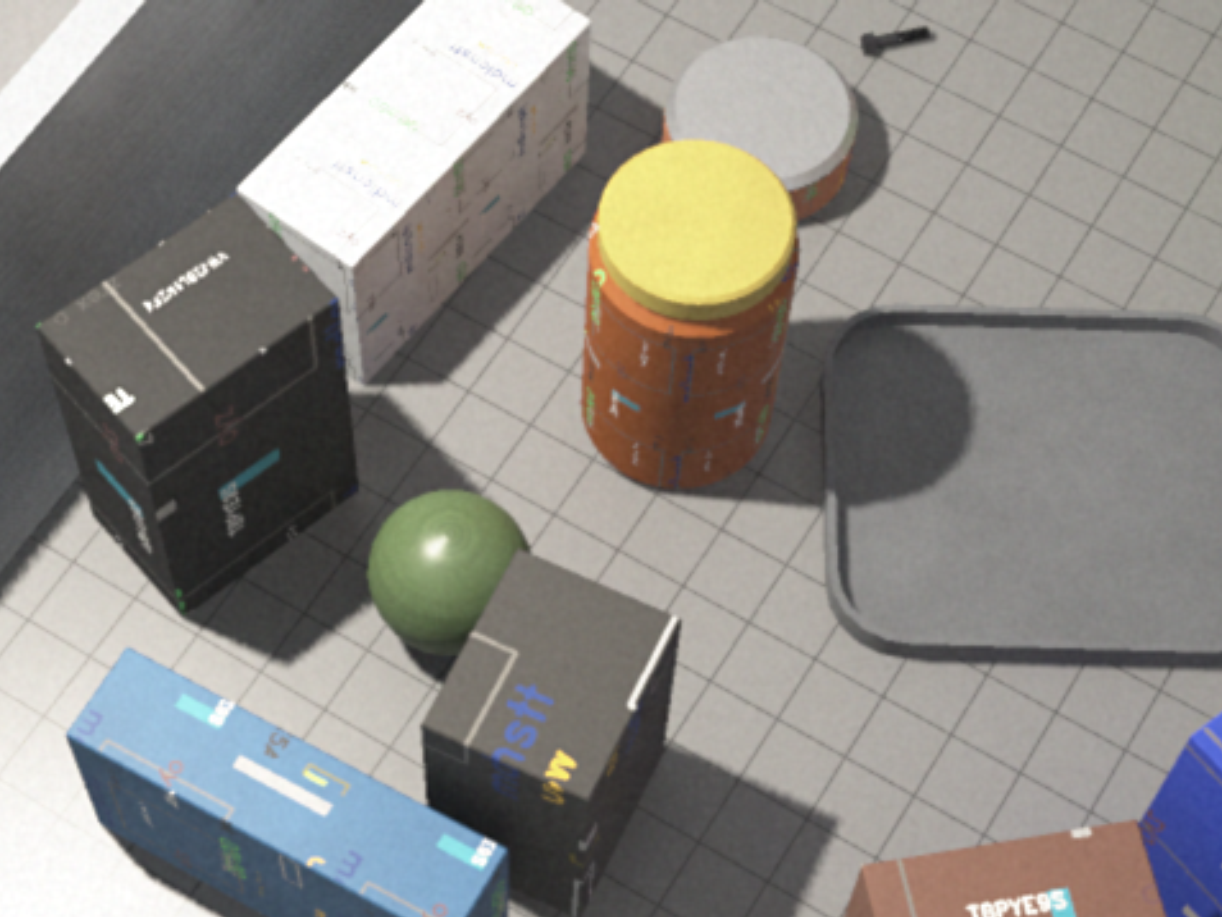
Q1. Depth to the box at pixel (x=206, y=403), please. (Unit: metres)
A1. 0.963 meters

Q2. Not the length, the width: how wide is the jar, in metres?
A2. 0.078 meters

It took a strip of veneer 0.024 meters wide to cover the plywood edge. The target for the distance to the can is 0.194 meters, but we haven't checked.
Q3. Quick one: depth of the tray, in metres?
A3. 1.11 meters

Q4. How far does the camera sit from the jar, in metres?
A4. 0.987 meters

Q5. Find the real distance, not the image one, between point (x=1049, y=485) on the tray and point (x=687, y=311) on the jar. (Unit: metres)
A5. 0.21 meters

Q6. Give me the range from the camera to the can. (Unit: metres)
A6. 1.154 meters

